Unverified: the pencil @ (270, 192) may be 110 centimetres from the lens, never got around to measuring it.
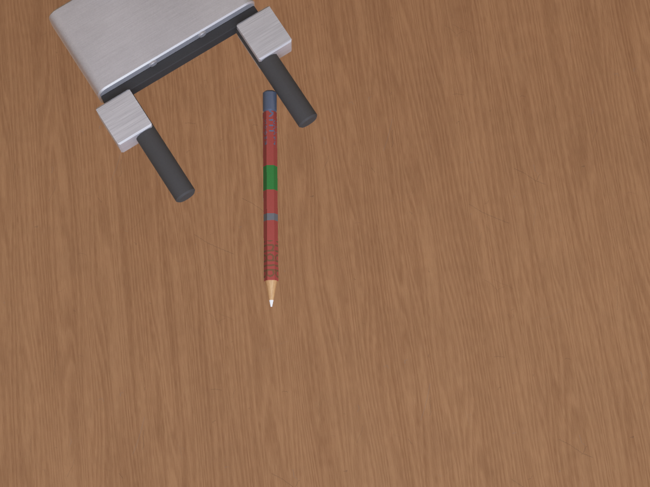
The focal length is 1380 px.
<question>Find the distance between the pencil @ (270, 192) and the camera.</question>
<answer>79.8 centimetres</answer>
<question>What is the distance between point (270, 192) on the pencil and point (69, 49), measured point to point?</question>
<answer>14.6 centimetres</answer>
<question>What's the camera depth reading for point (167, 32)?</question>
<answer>80.9 centimetres</answer>
